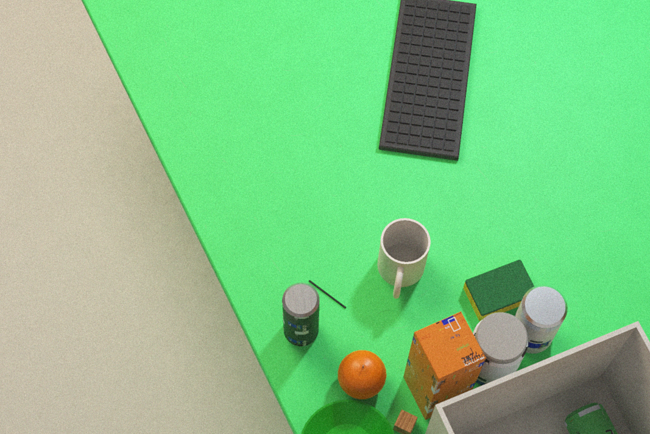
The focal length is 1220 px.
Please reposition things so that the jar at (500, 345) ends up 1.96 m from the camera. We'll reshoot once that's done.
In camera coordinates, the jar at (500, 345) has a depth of 1.72 m.
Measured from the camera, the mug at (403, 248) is 1.91 m away.
